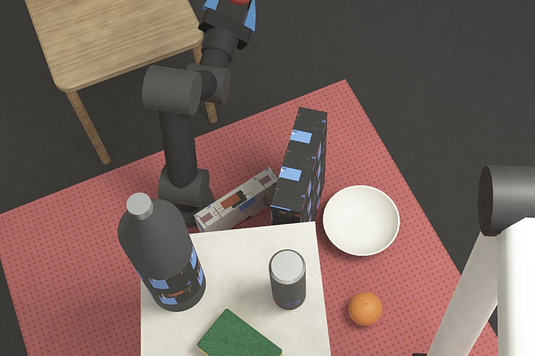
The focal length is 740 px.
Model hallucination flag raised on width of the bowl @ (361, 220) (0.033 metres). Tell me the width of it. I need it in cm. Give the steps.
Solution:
Depth ≈ 151.7 cm
Edge pixels: (323, 220), (399, 220)
Size in the image = 399 − 323 = 76 px
Real size = depth × size in the image ÷ focal length = 151.7 × 76 ÷ 740 = 15.6 cm
